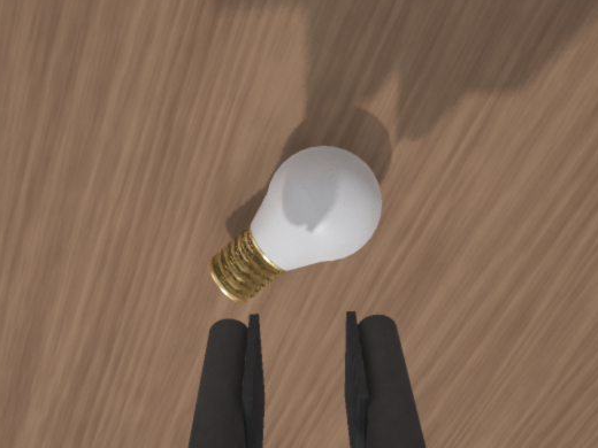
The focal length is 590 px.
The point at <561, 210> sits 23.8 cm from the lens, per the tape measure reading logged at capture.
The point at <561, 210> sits 23.8 cm from the camera.
